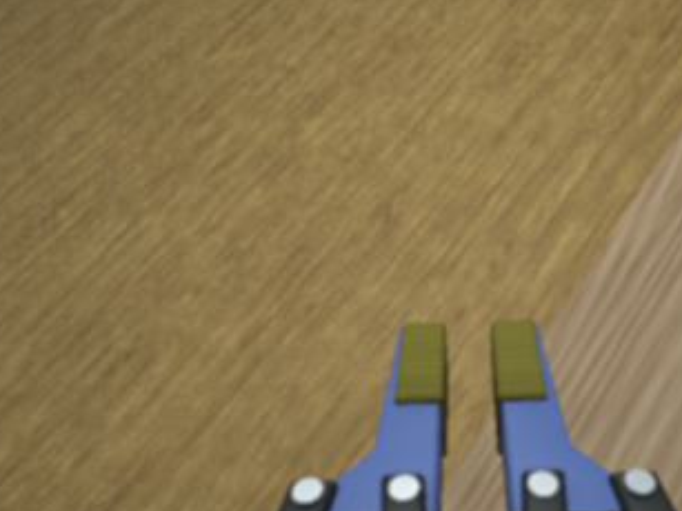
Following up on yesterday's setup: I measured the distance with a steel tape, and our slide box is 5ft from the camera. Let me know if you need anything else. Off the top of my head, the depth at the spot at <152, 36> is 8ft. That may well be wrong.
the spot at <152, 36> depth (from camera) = 7ft
